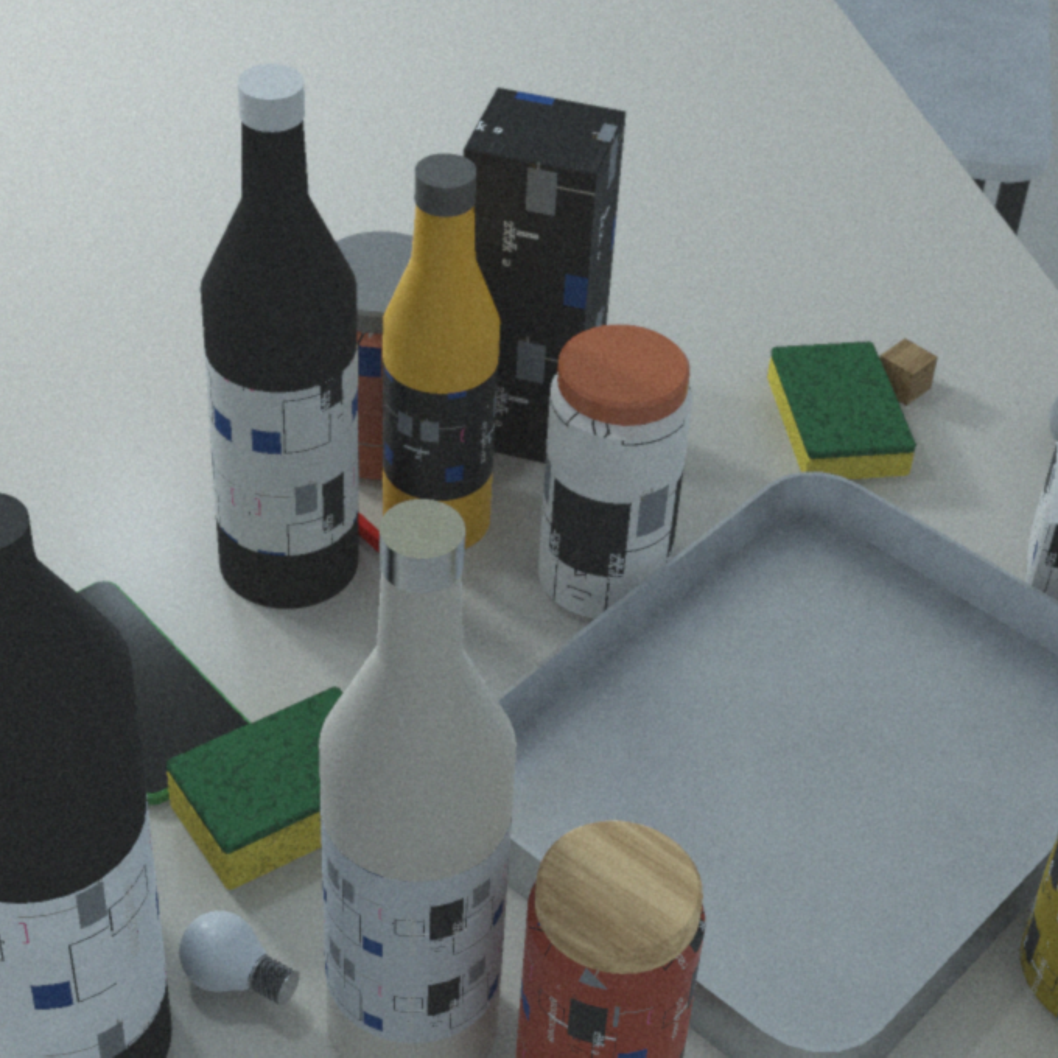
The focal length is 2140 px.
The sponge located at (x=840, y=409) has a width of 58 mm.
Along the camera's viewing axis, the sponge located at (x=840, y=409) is 1031 mm out.
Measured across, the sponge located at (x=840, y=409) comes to 58 mm.
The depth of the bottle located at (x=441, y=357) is 902 mm.
